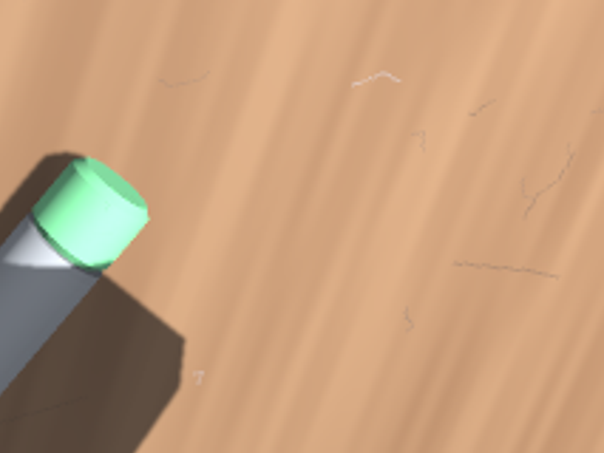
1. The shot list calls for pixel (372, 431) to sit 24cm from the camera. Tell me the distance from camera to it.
Approximately 18.8cm.
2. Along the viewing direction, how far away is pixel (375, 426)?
Looks like 18.8cm.
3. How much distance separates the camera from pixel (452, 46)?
I'd estimate 16.9cm.
